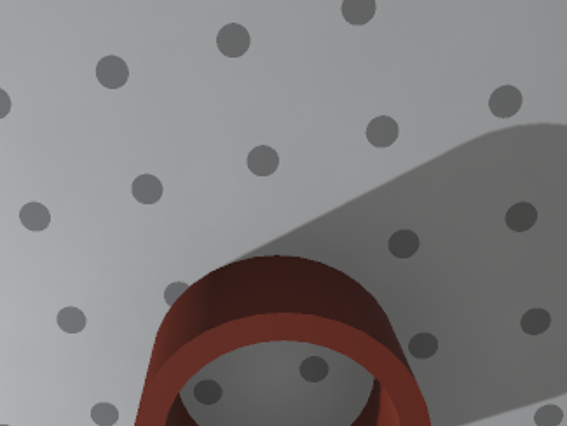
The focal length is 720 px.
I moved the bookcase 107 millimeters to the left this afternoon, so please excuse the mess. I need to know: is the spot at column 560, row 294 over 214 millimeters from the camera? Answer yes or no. Yes
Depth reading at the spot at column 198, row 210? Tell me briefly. I'd say 254 millimeters.
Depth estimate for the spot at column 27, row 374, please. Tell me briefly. It's roughly 269 millimeters from the lens.
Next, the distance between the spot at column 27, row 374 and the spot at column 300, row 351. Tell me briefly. That's roughly 105 millimeters.
